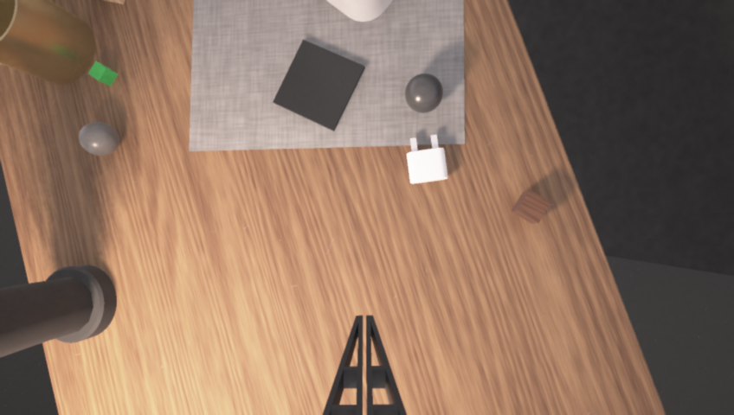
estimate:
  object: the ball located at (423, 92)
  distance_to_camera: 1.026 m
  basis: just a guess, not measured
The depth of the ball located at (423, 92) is 0.37 m.
